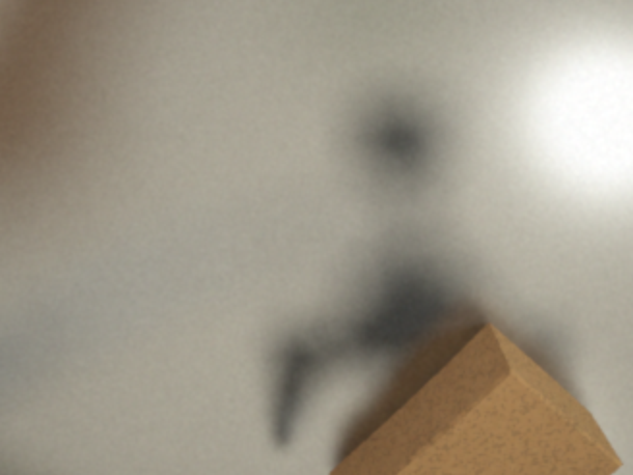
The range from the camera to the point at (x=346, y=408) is 13.1 cm.
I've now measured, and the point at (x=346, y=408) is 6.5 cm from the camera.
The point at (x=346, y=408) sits 6.5 cm from the camera.
